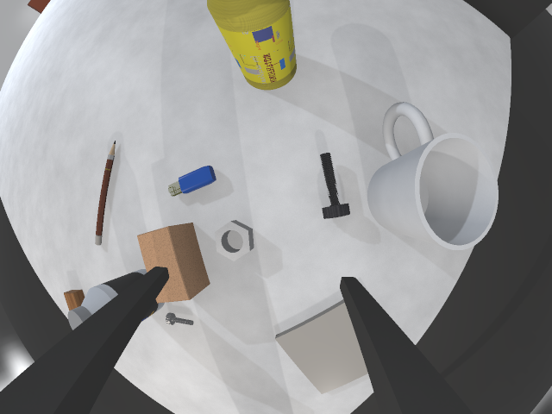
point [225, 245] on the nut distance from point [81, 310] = 0.15 metres
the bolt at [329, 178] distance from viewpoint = 0.19 metres
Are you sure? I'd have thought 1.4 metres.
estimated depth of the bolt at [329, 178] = 0.19 metres
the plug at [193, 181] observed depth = 0.21 metres
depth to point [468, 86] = 0.18 metres
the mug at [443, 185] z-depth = 0.16 metres
